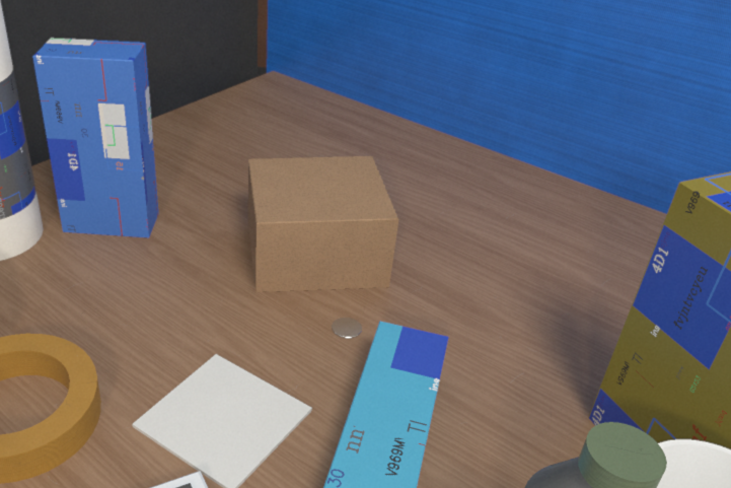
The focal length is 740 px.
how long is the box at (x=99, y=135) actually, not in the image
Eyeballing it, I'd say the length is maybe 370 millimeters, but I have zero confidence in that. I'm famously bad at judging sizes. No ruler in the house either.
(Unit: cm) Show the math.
Depth ≈ 64.2 cm
Opposite edges: (88, 40), (104, 235)
Apparent span = √((104 - 88)² + (235 - 40)²) = 196 px
Actual span = depth × apparent span / focal length = 64.2 × 196 / 740 = 17.0 cm
